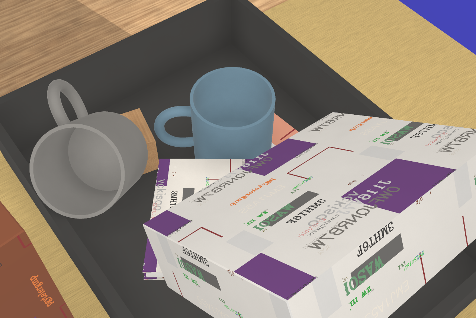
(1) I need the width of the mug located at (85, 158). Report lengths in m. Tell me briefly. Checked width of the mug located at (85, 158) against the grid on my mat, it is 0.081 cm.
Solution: 0.081 cm can't be right. It looks like about 0.081 meters.
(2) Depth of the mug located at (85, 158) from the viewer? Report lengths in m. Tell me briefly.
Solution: The camera is 0.538 meters from the mug located at (85, 158).
